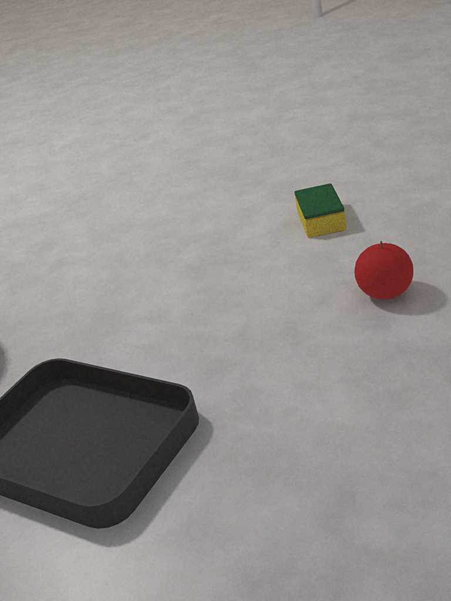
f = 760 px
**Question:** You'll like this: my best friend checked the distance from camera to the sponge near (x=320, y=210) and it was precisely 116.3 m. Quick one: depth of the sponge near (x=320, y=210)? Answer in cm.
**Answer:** I think there's been a mix-up: it looks like 116.3 cm, not 116.3 m.

